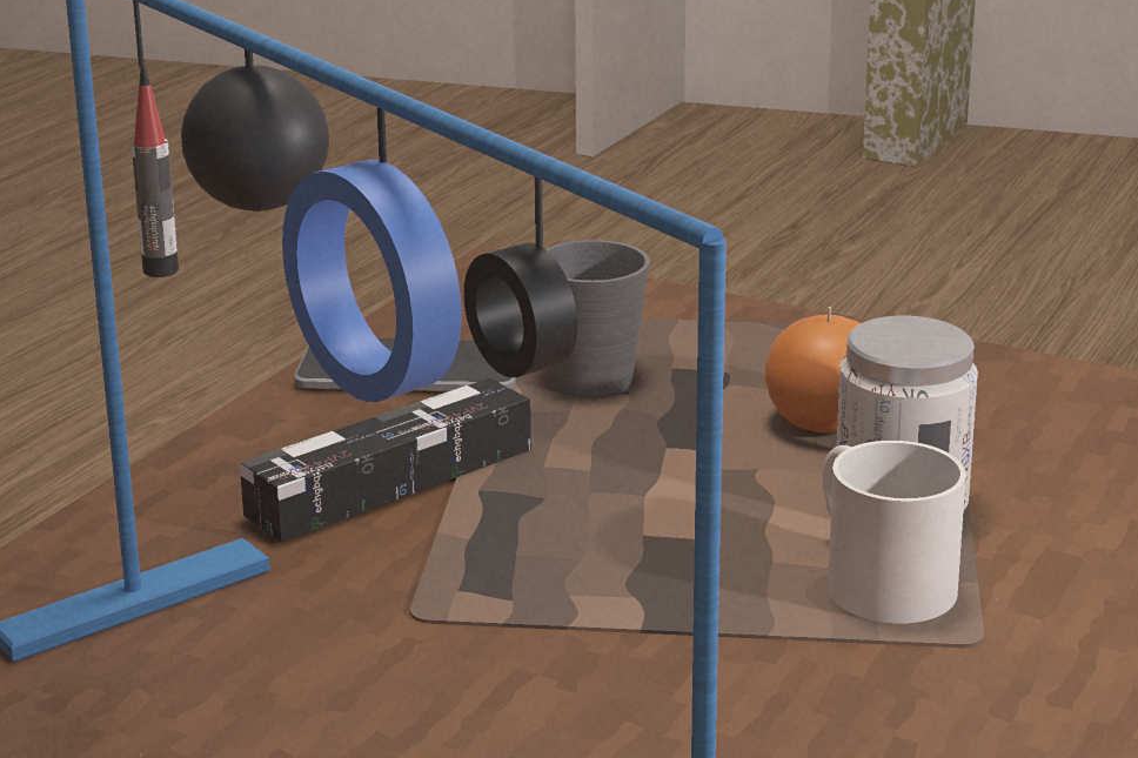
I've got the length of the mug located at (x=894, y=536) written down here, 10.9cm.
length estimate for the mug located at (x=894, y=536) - 10.9cm.
